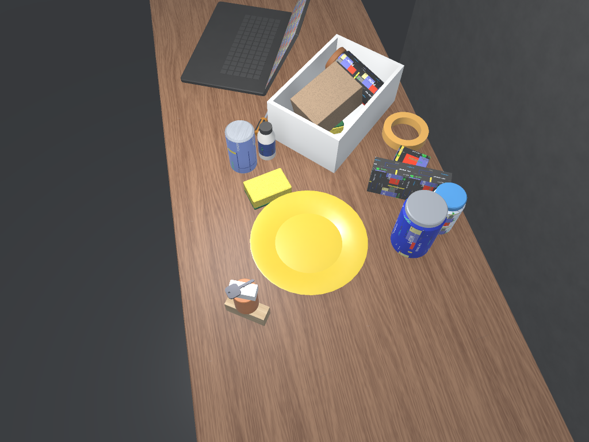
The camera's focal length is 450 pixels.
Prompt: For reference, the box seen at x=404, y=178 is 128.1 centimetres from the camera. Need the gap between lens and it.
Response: 128.1 centimetres

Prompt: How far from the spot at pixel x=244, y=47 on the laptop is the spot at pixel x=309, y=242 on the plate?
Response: 83.4 centimetres

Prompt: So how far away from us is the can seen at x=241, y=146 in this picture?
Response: 128.8 centimetres

